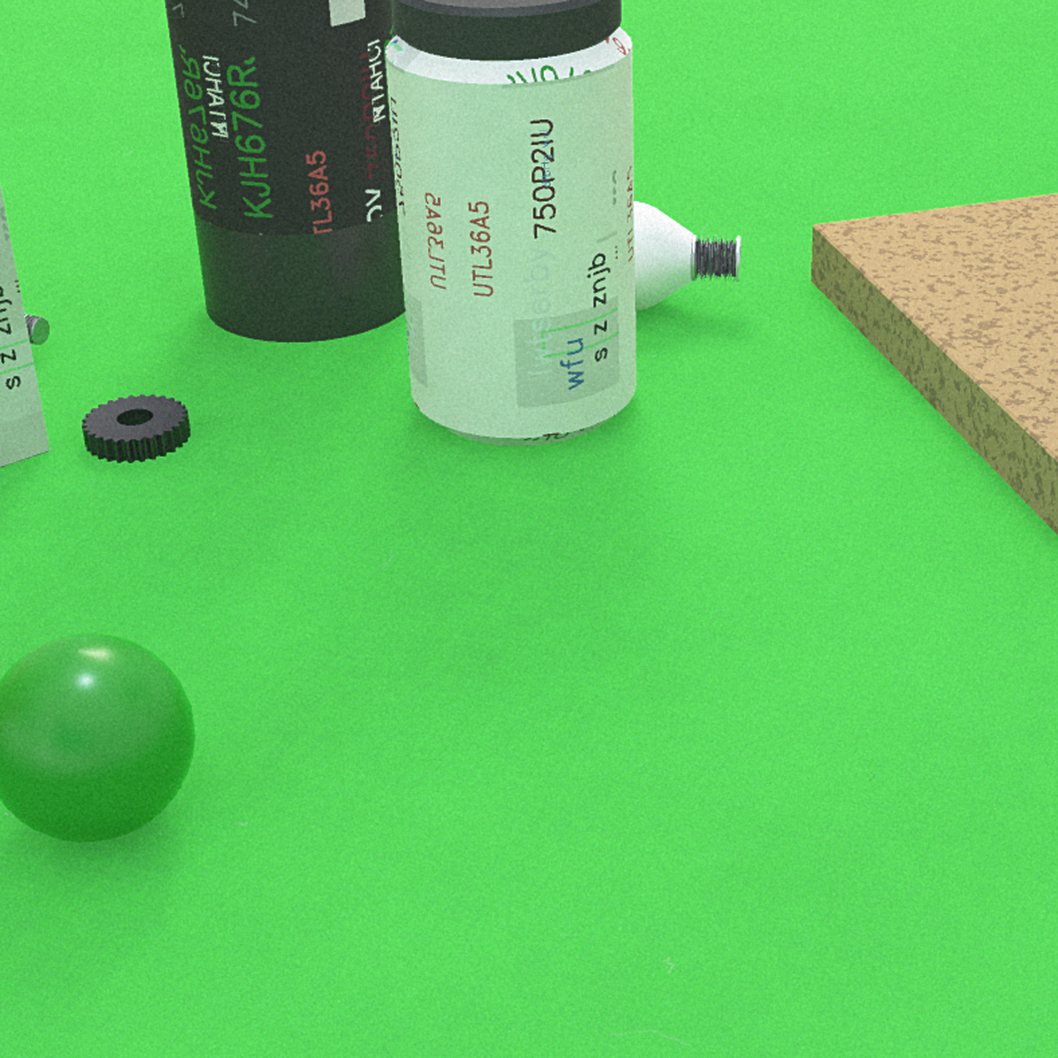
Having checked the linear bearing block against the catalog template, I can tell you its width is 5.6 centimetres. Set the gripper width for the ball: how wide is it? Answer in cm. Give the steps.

Depth: about 42.9 cm
Endpoints: (12, 812), (163, 661)
Span in pixels = sqrt((163 - 12)^2 + (812 - 661)^2) = 214 px
Focal length: about 1940 px
True span = depth * span in pixels / focal length = 42.9 * 214 / 1940 = 4.7 cm
